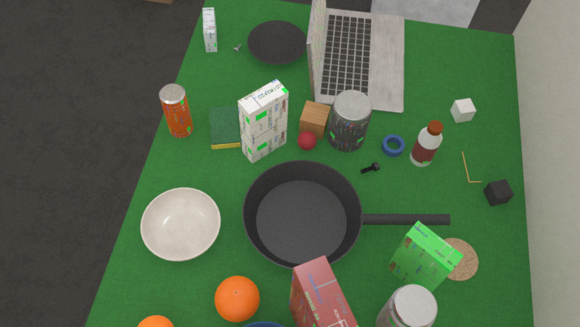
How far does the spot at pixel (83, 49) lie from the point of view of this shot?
229.1 centimetres, roughly.
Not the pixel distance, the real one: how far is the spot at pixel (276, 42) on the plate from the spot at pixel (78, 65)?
Close to 132 centimetres.
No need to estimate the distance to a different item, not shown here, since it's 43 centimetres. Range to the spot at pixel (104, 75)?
222.1 centimetres from the camera.
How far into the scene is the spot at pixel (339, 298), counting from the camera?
About 73.7 centimetres.
